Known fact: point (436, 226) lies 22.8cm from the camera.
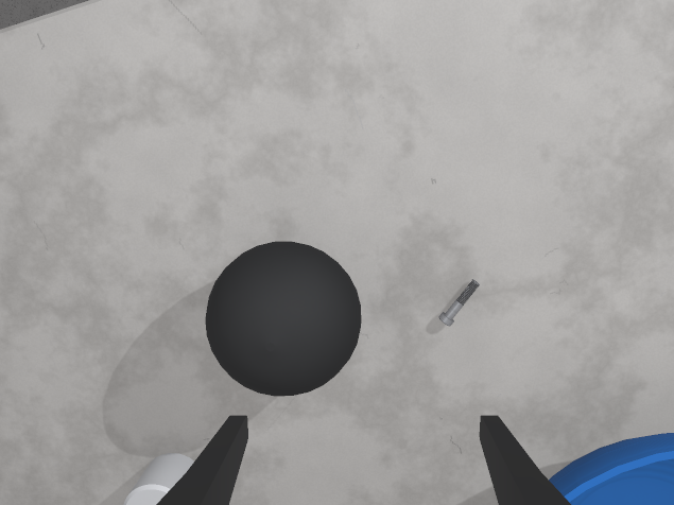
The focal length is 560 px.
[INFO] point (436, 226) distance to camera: 22.8cm
